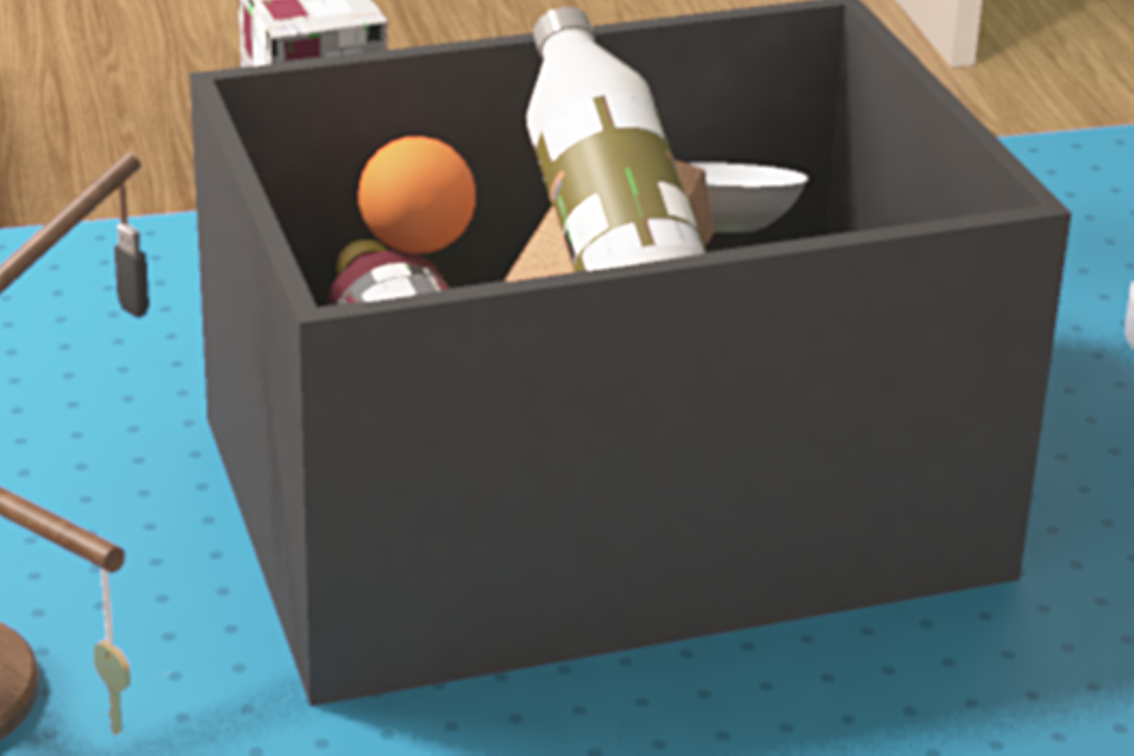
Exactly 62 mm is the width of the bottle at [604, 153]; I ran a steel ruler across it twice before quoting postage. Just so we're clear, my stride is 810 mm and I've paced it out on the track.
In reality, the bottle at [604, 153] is 62 mm wide.
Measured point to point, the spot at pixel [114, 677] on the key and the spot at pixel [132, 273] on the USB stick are 218 mm apart.
